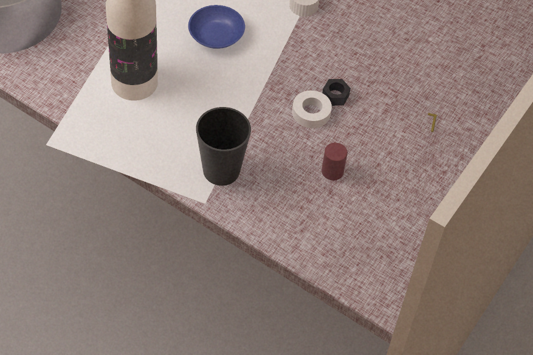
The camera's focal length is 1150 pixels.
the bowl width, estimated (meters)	0.09
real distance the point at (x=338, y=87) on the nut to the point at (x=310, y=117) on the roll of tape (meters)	0.09
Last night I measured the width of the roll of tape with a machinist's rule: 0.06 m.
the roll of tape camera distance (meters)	1.79
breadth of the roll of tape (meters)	0.06
